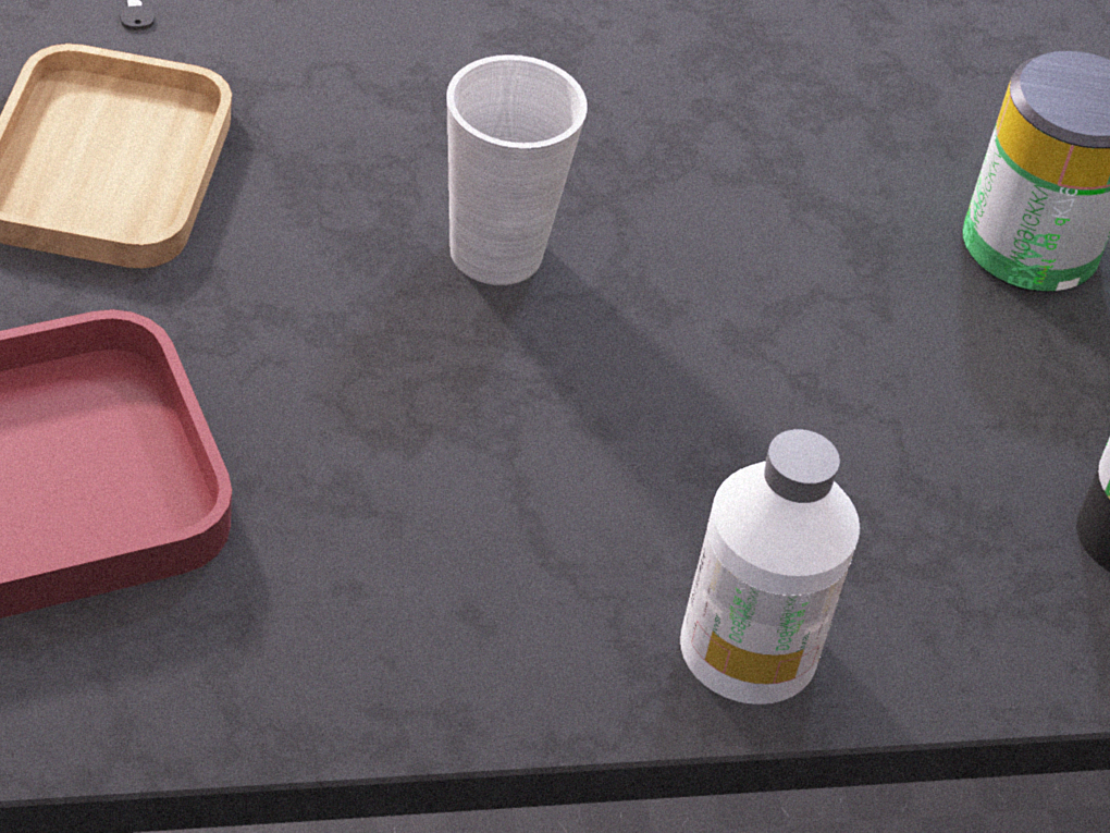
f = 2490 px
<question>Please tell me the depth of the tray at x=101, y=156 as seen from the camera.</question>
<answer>It's 4.4ft away.</answer>
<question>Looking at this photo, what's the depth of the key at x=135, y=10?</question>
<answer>I'd estimate 4.7ft.</answer>
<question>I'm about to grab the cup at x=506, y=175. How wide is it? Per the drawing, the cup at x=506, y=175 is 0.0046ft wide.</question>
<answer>That 0.0046ft doesn't fit this picture. I'd estimate 0.2ft.</answer>
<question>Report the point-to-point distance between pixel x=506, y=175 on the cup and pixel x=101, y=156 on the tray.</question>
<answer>Somewhere around 0.8ft.</answer>
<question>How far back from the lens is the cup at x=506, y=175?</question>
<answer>Its depth is about 4ft.</answer>
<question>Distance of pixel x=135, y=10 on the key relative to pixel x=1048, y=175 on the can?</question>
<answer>Around 1.7ft.</answer>
